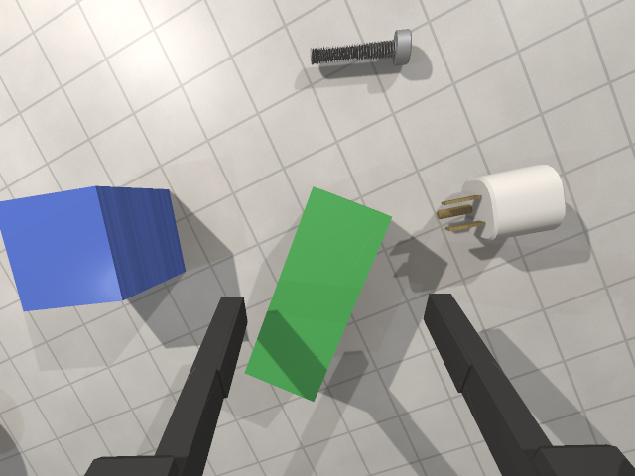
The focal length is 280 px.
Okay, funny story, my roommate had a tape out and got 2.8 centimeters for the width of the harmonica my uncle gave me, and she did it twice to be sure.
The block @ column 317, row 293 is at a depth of 13 centimeters.
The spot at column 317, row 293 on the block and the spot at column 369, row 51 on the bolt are 12 centimeters apart.
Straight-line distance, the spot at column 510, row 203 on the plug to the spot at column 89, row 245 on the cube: 19 centimeters.
